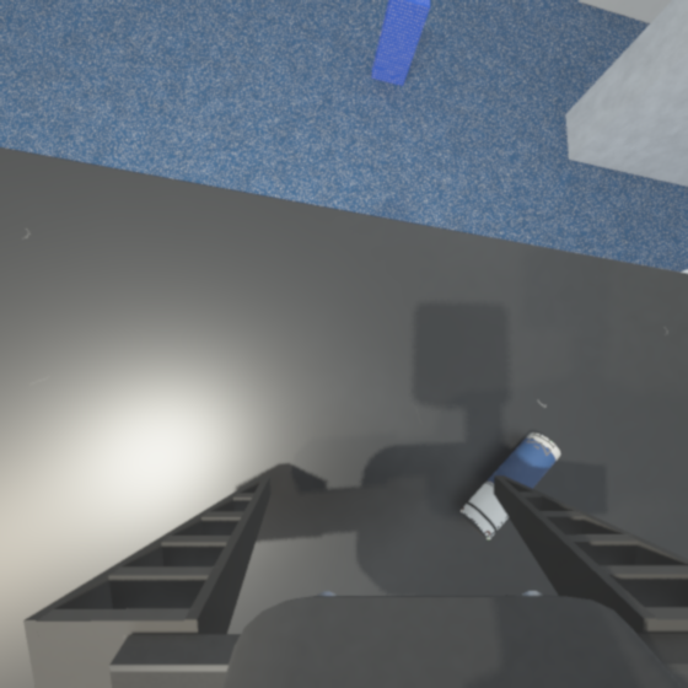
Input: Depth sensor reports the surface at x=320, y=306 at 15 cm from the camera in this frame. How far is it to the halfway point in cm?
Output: That comes to 7.5 cm.
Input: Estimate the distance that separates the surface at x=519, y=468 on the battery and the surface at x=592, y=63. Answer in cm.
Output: I get 239.9 cm.
